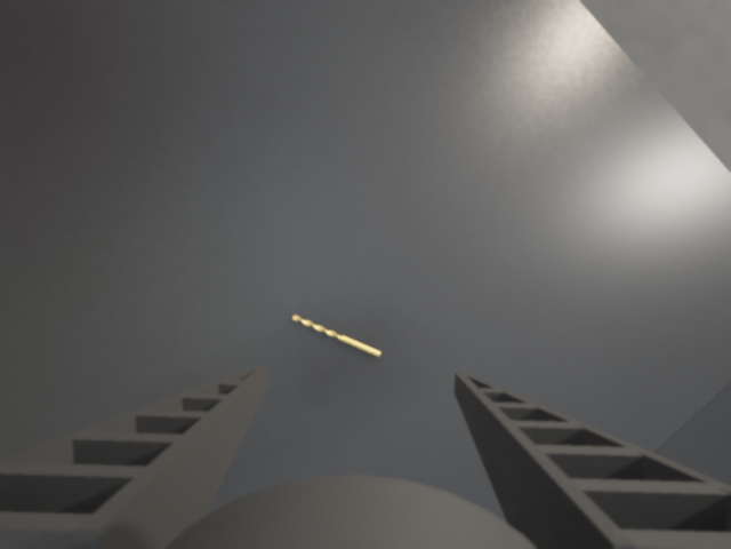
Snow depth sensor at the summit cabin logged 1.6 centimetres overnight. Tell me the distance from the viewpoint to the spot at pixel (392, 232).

It's about 25.9 centimetres away.

